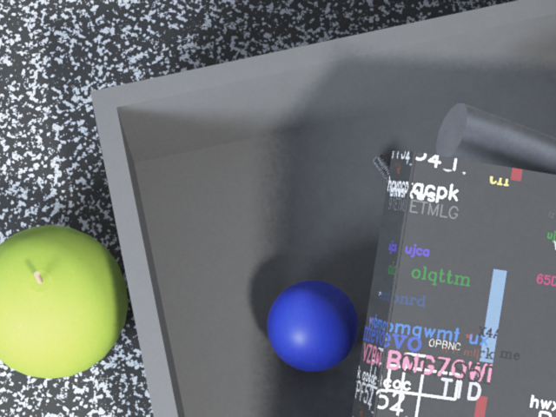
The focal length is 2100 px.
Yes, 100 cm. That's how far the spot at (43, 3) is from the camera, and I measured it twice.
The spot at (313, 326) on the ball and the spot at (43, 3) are 22 cm apart.
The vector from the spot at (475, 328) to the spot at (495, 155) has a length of 10 cm.
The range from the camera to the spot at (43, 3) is 100 cm.
